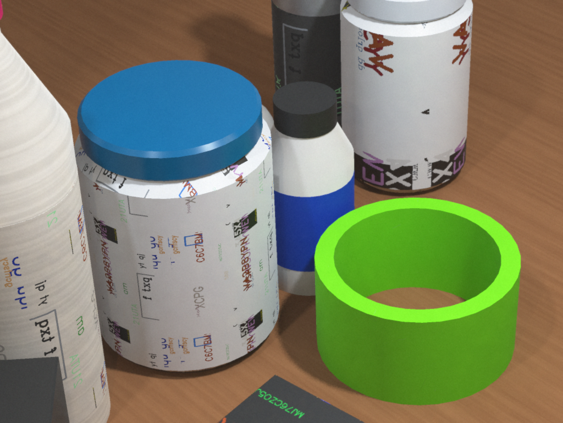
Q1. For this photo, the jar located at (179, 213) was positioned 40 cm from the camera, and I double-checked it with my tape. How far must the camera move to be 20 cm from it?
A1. 20 cm

